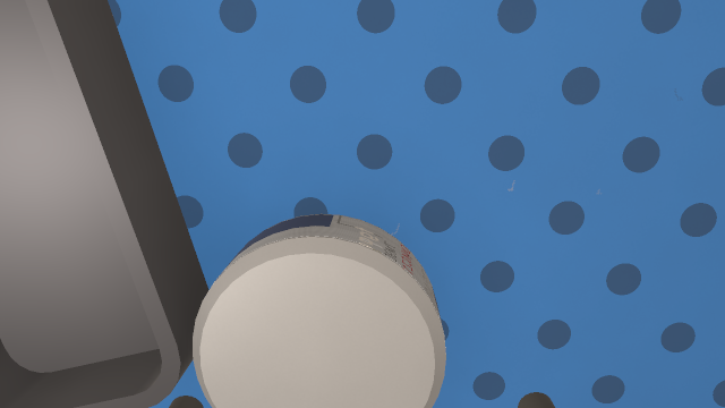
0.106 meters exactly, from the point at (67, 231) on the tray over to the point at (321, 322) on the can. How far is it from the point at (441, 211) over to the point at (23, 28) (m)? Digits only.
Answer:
0.158
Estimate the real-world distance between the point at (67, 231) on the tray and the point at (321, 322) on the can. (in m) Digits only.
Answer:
0.106
